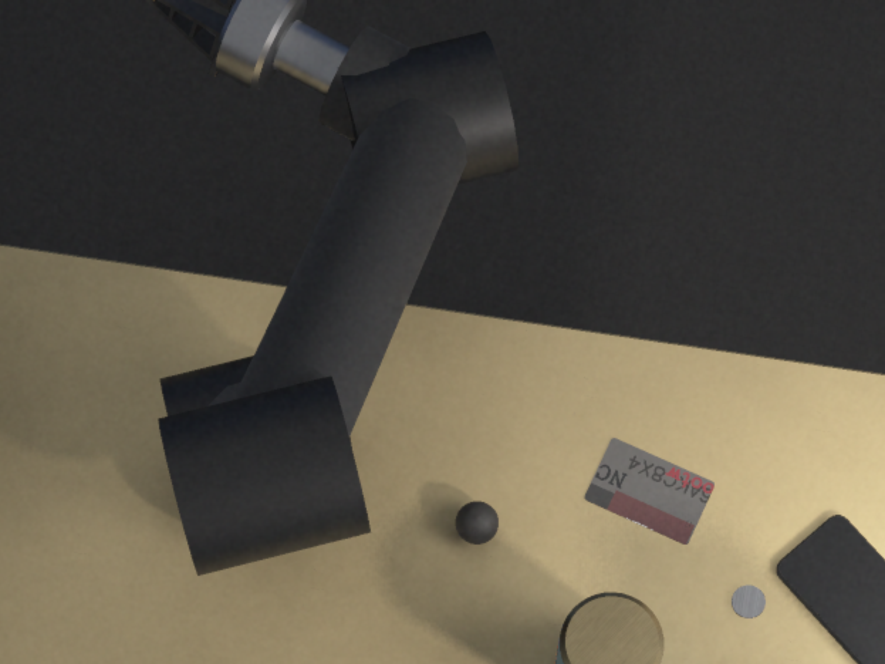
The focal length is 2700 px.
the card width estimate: 0.05 m
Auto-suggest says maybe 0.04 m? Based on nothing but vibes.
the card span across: 0.05 m
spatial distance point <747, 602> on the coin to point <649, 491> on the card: 0.11 m
